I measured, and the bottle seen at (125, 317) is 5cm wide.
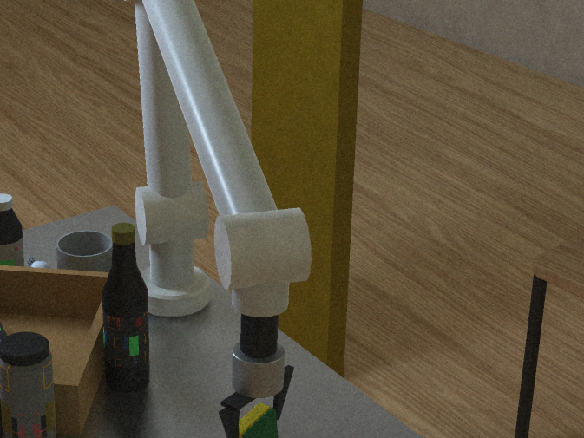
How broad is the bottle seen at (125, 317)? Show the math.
True span ≈ 5.0 cm, as given
Answer: 5.0 cm
